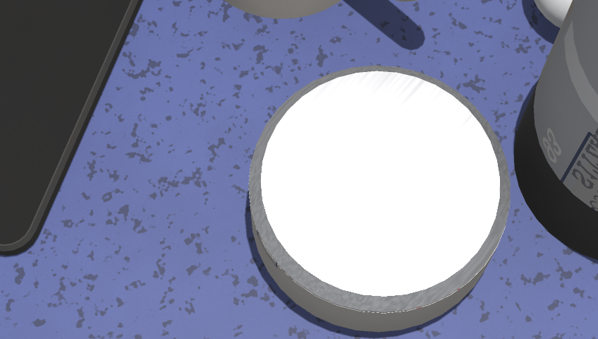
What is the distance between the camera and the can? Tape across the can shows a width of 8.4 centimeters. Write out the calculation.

Physical size = 8.4 cm (given)
Endpoints: (250, 209), (510, 187)
Apparent size = √((510 − 250)² + (209 − 187)²) = 261 px
Focal length ≈ 1260 px
Distance from the camera = focal length × physical size ÷ apparent size = 1260 × 8.4 ÷ 261 = 40.6 cm
